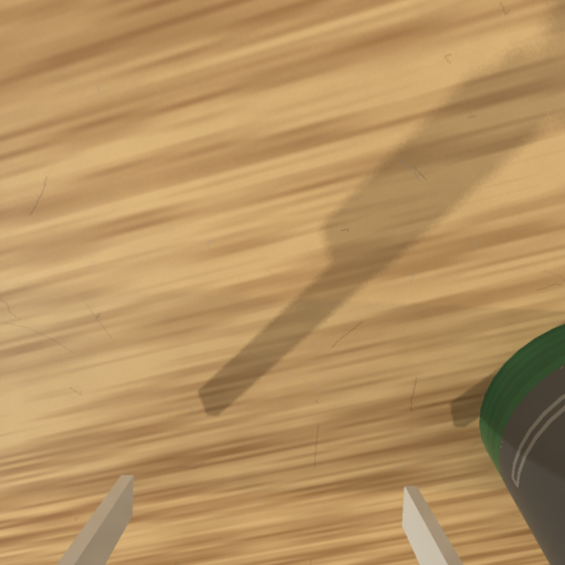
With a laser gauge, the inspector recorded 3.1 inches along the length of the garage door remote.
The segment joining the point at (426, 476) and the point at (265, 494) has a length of 2.2 inches.
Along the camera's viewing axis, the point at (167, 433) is 5.9 inches out.
